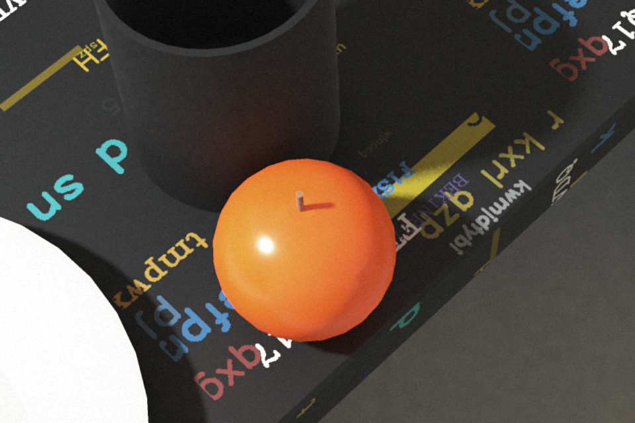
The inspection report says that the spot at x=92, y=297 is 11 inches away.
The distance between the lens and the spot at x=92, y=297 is 11 inches.
